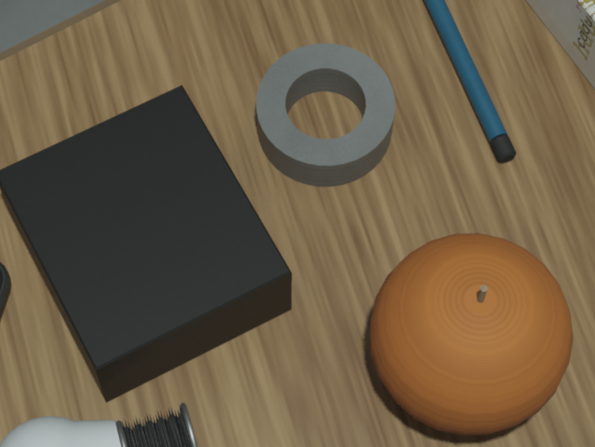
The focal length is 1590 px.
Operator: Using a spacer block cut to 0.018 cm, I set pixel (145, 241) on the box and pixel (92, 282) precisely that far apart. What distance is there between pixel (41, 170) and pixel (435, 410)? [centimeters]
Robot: They're about 17.3 cm apart.
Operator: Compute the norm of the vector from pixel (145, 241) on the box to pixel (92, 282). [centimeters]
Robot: That 0.018 cm doesn't fit this picture. I'd estimate 2.5 cm.
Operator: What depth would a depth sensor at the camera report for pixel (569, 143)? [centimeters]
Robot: About 64.6 cm.
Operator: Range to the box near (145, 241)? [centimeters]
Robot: It's 58.5 cm away.
